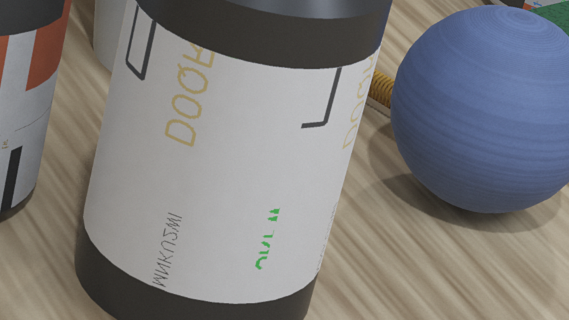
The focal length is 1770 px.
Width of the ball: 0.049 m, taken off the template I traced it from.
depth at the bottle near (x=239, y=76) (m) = 0.329
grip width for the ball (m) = 0.049
